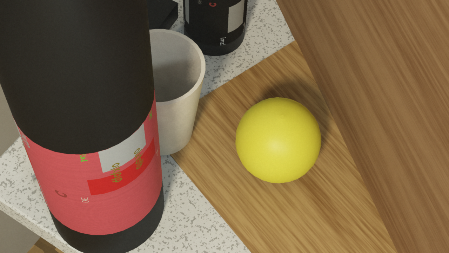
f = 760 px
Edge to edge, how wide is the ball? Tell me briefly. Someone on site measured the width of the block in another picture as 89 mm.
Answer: The ball has a width of 65 mm.
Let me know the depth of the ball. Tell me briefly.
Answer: Seen from the camera, the ball lies at a depth of 559 mm.
